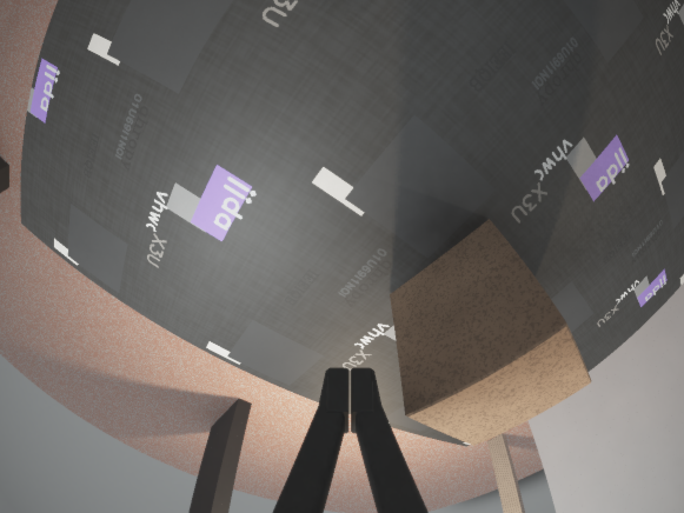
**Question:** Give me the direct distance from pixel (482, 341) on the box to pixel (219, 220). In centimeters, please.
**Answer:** around 14.2cm

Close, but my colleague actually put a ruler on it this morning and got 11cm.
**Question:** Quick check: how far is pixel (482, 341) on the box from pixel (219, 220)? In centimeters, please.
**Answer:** 11cm

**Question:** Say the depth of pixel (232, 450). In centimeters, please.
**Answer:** around 107.2cm

